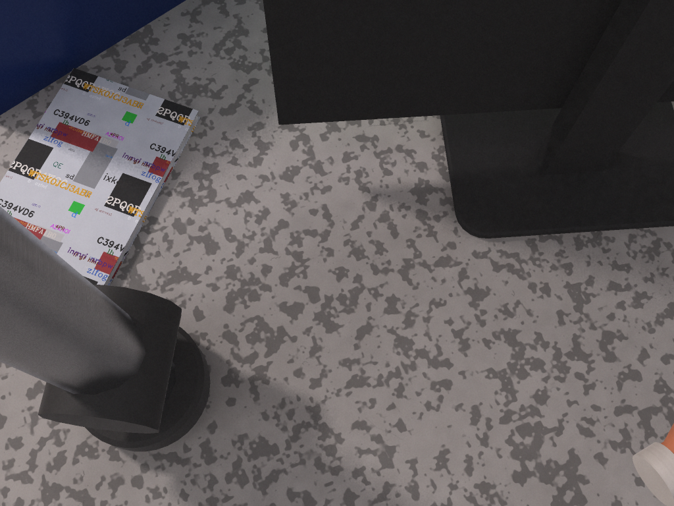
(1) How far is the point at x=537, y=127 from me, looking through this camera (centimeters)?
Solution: It's about 63.1 centimeters away.
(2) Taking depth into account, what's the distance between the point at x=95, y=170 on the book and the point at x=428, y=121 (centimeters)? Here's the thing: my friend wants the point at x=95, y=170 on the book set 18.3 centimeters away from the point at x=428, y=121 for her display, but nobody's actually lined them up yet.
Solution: Estimated: 30.9 centimeters.
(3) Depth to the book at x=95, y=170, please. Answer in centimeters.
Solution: It's roughly 60.8 centimeters from the lens.
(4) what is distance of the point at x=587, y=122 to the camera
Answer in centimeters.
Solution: Looks like 53.4 centimeters.
